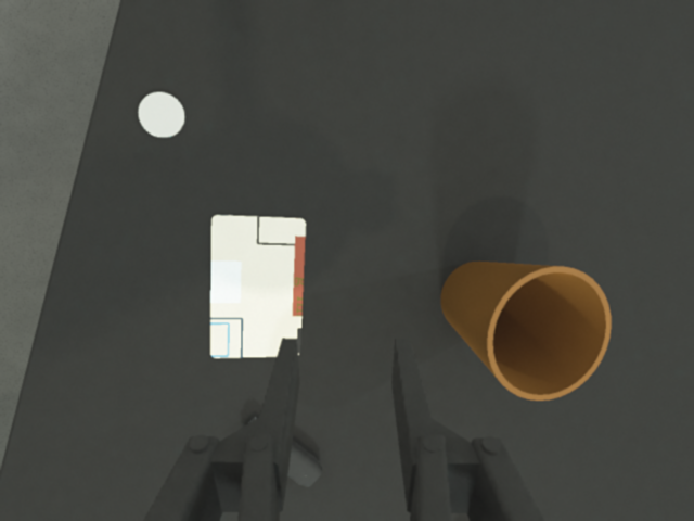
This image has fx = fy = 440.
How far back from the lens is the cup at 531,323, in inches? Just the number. 10.8
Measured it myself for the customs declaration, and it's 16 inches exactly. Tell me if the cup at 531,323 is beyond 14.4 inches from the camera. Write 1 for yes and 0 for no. 1
